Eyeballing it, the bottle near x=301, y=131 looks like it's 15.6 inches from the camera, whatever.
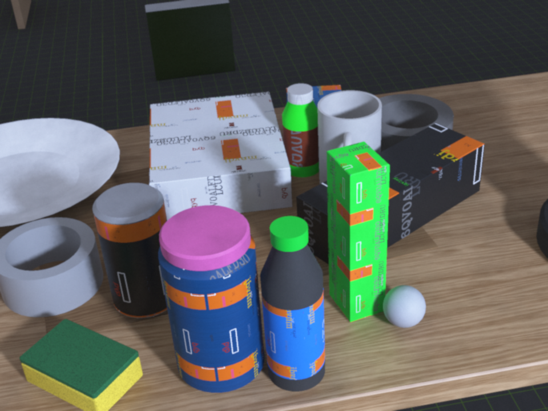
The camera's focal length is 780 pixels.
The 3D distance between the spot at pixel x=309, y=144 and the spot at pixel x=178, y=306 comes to 14.5 inches.
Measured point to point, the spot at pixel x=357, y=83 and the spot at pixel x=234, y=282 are 104.1 inches apart.
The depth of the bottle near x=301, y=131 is 36.8 inches.
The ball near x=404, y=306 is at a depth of 28.3 inches.
